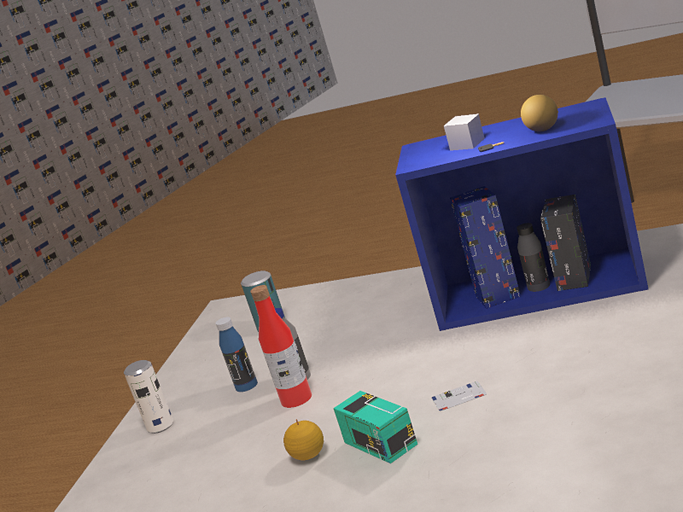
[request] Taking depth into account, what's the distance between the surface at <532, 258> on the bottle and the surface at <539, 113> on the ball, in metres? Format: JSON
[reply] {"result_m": 0.3}
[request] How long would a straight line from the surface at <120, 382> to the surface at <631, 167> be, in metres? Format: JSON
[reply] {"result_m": 2.17}
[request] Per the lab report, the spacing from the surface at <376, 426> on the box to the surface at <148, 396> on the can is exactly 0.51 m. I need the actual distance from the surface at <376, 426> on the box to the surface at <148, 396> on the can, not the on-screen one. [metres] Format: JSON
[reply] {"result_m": 0.51}
